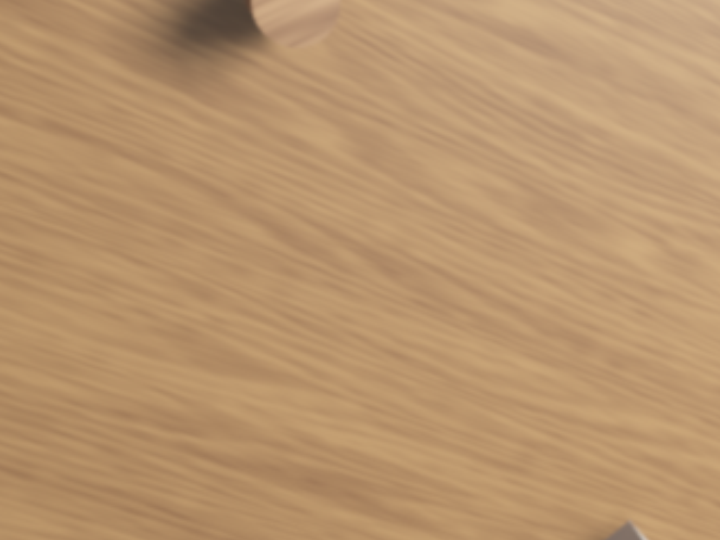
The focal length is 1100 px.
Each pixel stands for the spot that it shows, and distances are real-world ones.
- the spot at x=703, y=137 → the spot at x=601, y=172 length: 3.4 centimeters
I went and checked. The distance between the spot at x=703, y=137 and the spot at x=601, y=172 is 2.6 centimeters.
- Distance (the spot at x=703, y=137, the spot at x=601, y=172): 2.6 centimeters
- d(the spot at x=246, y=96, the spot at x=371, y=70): 2.7 centimeters
